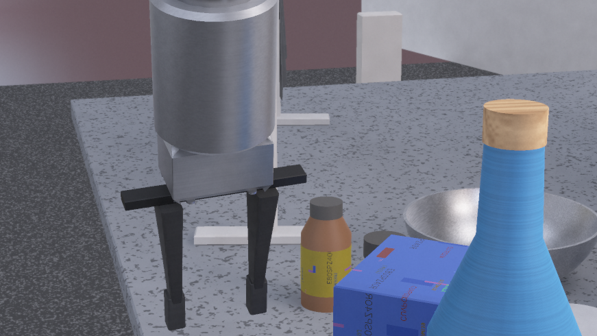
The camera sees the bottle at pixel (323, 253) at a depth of 103.9 cm.
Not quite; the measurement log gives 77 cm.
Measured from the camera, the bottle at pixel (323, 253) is 77 cm away.
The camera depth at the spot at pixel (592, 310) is 71.9 cm.
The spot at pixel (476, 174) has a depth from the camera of 108.8 cm.
